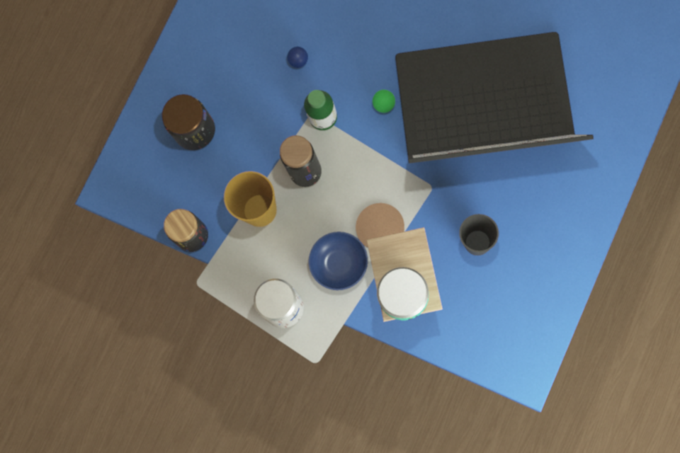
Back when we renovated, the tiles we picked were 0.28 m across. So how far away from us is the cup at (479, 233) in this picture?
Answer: roughly 1.96 m
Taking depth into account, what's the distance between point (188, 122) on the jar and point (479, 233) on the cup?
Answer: roughly 0.56 m
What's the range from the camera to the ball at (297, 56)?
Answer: roughly 2.02 m
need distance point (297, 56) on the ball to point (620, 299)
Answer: roughly 1.08 m
